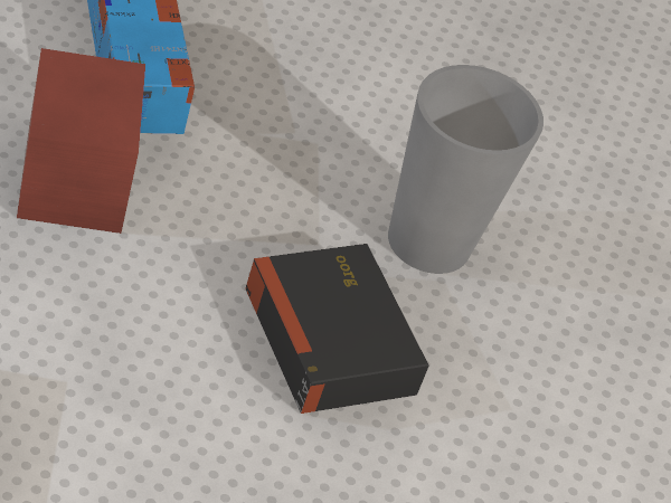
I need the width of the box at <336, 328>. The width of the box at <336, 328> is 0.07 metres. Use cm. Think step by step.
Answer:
Physical size = 7.0 cm (from the question)
No estimate is needed, so the answer is 7.0 cm.
